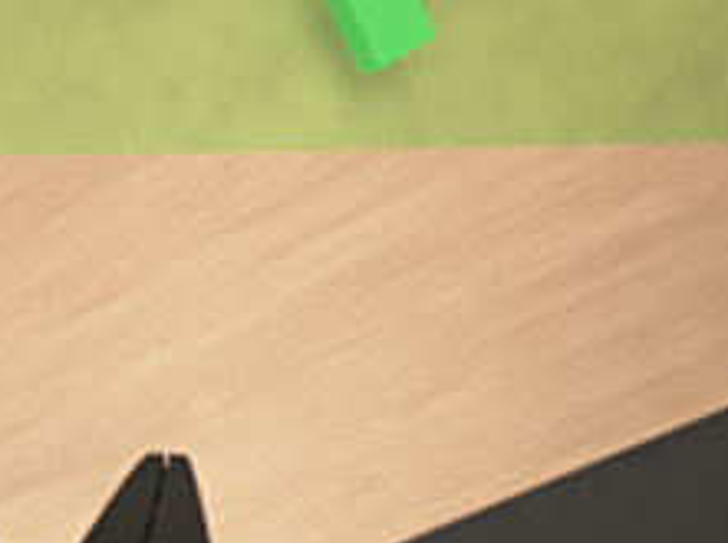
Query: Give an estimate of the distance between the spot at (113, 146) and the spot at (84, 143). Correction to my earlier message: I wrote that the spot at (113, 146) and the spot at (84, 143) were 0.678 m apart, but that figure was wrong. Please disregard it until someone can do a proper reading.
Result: approximately 0.018 m
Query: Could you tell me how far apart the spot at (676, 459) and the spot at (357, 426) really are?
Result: approximately 1.355 m
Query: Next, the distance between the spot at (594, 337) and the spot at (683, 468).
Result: approximately 1.307 m
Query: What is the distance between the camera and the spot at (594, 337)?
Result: approximately 0.469 m
